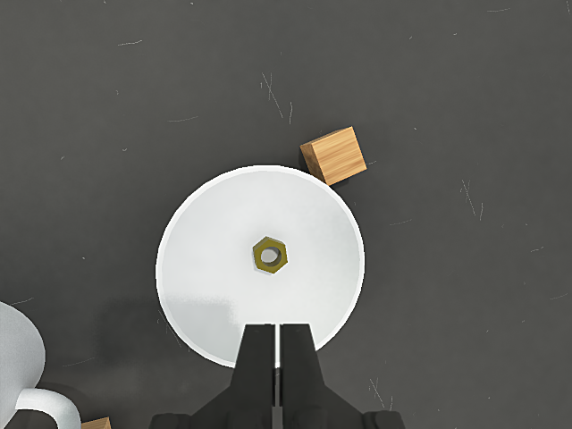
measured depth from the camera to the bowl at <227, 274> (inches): 9
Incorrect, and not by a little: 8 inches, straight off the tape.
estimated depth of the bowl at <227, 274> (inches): 8
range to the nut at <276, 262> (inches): 8
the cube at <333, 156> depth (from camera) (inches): 7
